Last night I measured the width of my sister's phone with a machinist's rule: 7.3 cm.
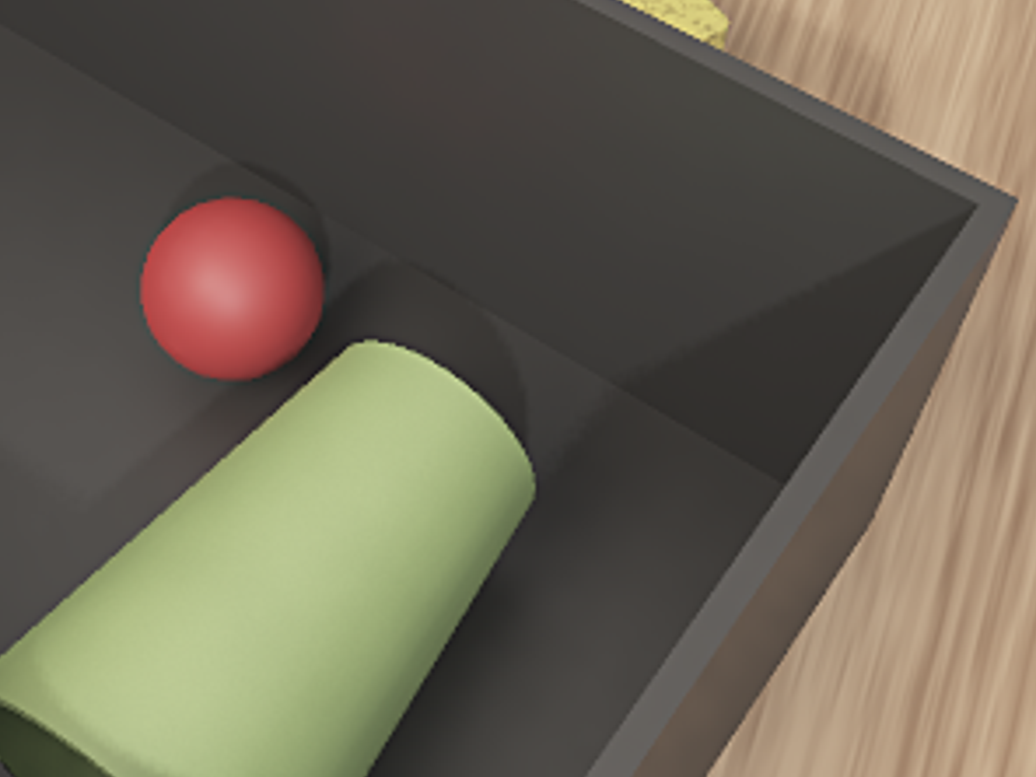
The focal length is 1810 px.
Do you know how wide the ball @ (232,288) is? 4.1 cm
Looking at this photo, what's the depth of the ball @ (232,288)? 40.6 cm
